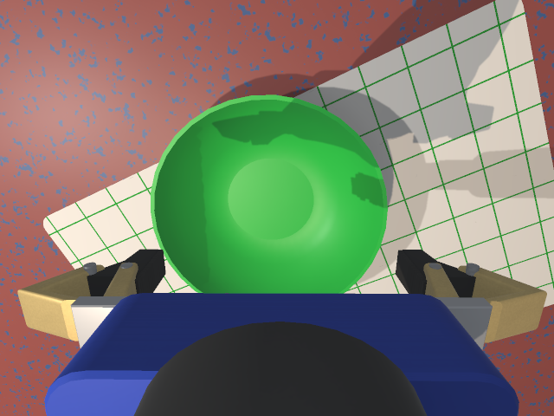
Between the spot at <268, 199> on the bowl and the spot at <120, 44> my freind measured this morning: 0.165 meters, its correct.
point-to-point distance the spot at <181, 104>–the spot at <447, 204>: 0.238 meters
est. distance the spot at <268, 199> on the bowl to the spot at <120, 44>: 0.165 meters
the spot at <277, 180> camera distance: 0.278 meters
